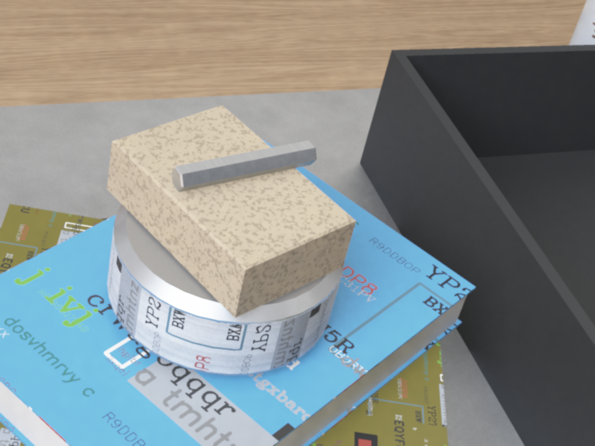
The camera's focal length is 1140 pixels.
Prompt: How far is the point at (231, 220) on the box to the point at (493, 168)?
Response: That's roughly 12.1 inches.

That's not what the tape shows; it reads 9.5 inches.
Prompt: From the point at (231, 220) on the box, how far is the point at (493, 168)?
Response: I get 9.5 inches.

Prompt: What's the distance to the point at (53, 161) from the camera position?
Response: 18.3 inches from the camera.

